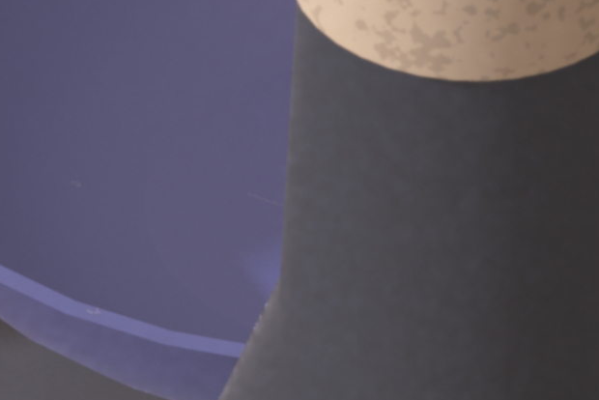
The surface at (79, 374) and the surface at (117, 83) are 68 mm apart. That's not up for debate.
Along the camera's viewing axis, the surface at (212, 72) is 620 mm out.
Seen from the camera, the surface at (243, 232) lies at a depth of 588 mm.
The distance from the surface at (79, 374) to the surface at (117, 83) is 68 mm.
